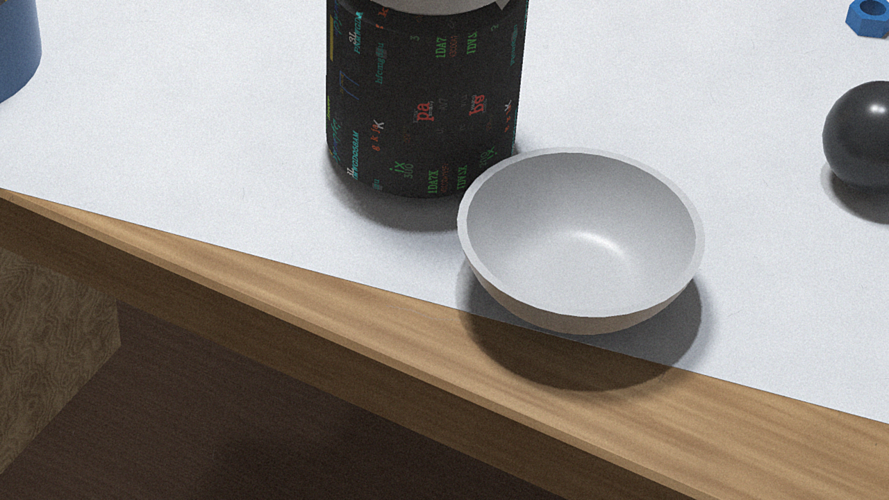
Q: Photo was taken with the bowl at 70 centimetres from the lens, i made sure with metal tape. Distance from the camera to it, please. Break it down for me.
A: Depth ~ 70.0 cm (your figure)
Answer: 70.0 cm
